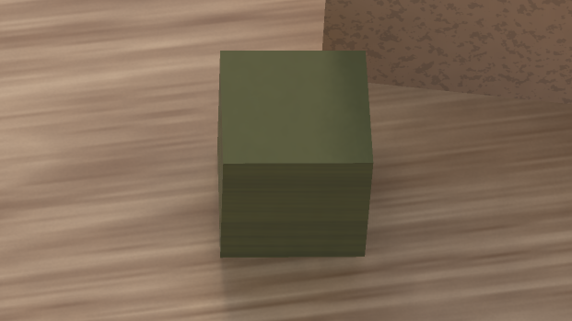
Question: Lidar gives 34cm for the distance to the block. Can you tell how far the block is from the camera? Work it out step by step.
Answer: Distance from the camera = 34.0 cm (as stated)
So the depth is 34.0 cm.
